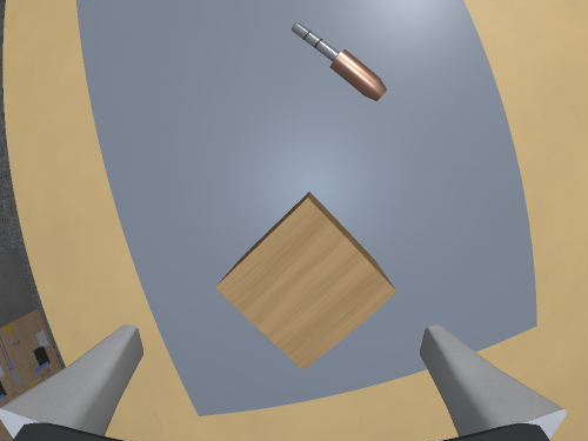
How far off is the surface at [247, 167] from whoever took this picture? 18.3 cm
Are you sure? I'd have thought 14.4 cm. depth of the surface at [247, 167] 18.3 cm
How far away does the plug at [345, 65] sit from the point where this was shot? 16.1 cm
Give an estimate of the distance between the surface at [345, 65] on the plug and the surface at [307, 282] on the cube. 10.8 cm
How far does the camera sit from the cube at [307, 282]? 13.5 cm
